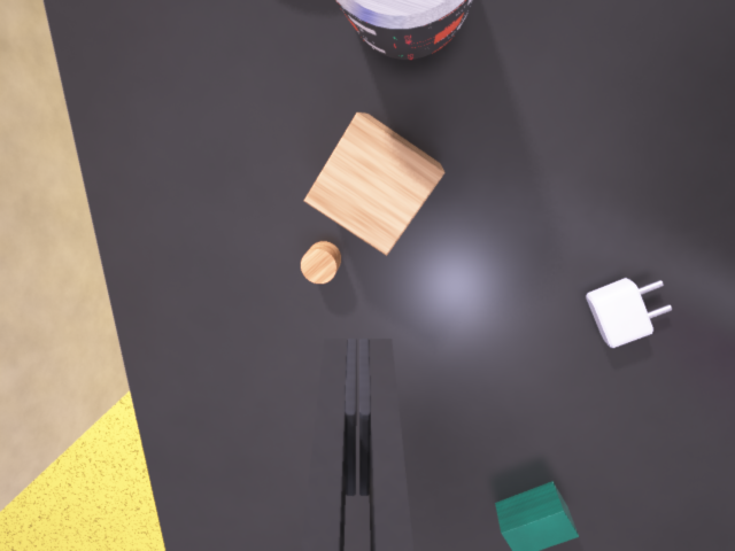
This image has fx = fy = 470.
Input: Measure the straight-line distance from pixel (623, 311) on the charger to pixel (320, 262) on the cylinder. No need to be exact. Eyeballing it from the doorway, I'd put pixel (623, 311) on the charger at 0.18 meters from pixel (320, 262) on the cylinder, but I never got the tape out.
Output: 0.2 meters
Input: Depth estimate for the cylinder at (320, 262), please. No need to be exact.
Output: 0.32 meters
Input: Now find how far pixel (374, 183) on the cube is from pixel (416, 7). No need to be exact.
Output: 0.09 meters
